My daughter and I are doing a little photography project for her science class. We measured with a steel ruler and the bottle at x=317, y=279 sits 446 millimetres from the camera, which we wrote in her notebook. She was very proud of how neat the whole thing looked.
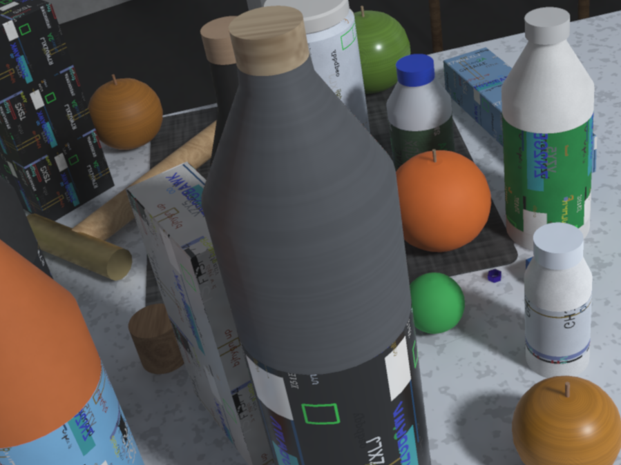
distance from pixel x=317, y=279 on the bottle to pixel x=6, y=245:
158 millimetres.
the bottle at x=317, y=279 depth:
446 millimetres.
